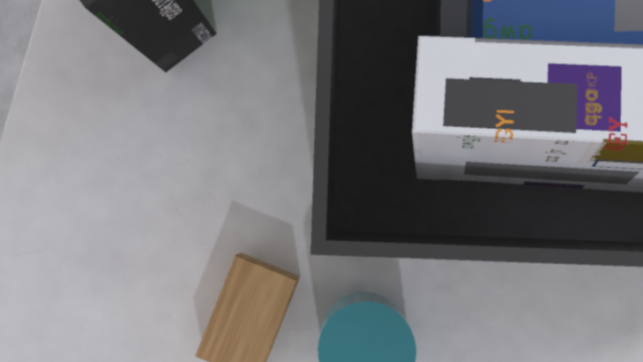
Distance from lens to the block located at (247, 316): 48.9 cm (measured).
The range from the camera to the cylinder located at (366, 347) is 45.7 cm.
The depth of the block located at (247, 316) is 48.9 cm.
